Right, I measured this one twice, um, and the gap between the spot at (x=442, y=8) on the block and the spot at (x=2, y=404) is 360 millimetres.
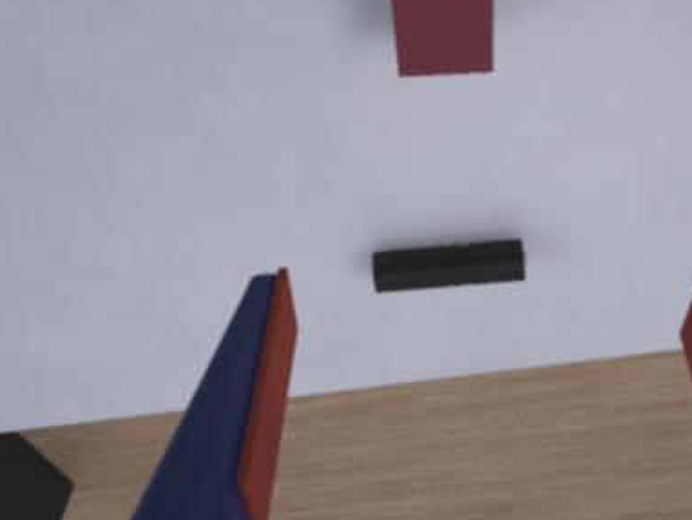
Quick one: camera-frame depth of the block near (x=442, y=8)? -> 218 millimetres
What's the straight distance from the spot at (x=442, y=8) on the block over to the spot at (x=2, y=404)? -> 360 millimetres
